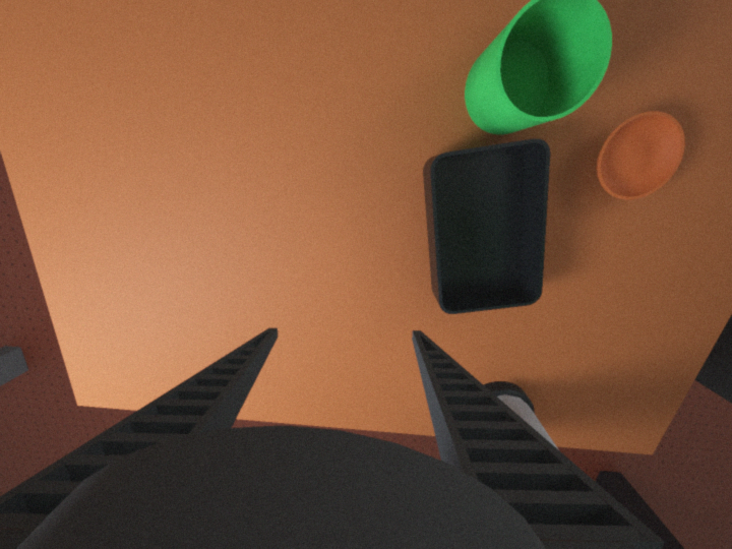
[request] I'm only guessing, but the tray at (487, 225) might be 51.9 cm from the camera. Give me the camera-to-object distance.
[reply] Roughly 32.5 cm
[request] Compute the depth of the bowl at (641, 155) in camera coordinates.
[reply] Roughly 29.7 cm
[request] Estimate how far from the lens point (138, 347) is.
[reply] Roughly 39.2 cm
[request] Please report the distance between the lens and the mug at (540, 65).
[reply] Roughly 27.4 cm
